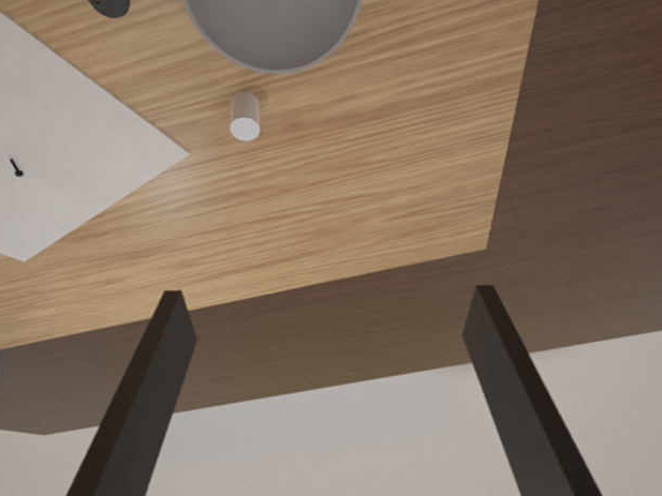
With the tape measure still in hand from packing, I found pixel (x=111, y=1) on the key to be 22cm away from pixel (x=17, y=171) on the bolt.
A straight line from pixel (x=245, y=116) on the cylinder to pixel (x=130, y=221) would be 25cm long.
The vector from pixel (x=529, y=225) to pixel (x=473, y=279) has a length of 59cm.
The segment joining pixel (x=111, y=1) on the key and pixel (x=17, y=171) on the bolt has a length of 22cm.
